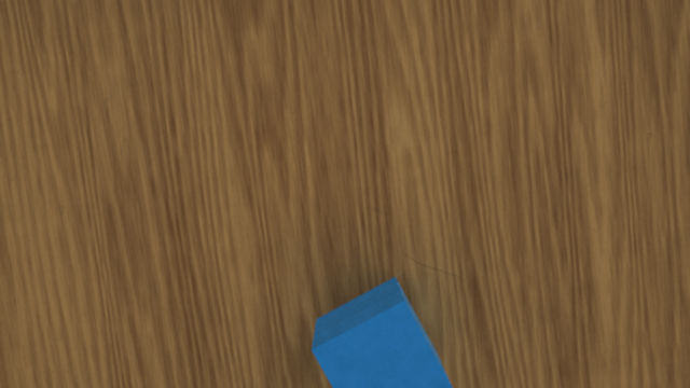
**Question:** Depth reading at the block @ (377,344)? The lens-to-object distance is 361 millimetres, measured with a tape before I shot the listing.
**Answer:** 361 millimetres

